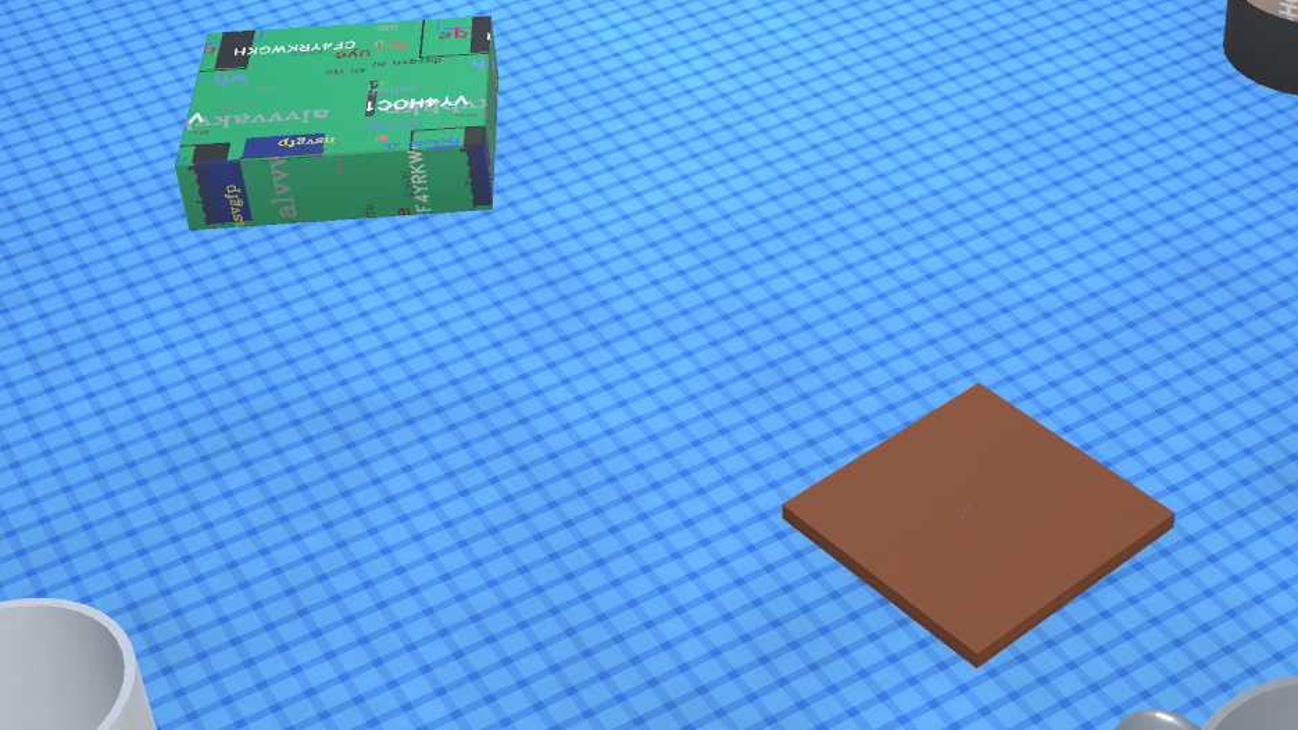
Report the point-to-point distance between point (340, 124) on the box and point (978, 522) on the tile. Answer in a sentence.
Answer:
The vector from point (340, 124) on the box to point (978, 522) on the tile has a length of 356 mm.
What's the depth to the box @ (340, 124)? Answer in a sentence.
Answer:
Relative to the camera, the box @ (340, 124) sits at a depth of 986 mm.
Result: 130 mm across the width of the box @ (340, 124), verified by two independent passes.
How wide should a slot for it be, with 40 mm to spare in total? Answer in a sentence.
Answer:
That would be 170 mm.
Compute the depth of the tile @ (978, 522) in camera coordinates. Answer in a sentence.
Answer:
In camera coordinates, the tile @ (978, 522) has a depth of 785 mm.
